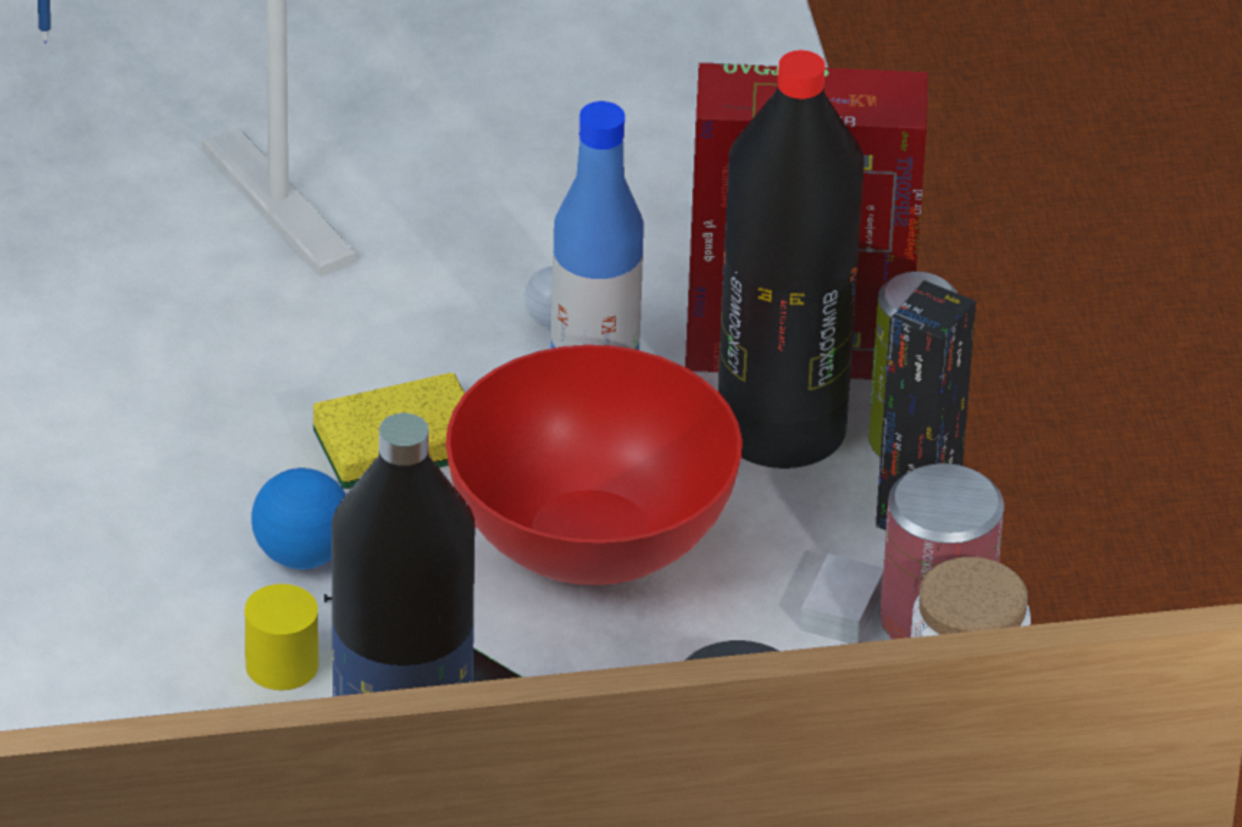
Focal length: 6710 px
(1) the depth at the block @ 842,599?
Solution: ~4.36m.
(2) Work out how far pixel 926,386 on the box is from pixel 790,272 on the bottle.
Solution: ~0.12m.
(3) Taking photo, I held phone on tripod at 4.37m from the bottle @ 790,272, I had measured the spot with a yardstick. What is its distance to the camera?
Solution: 4.37m.
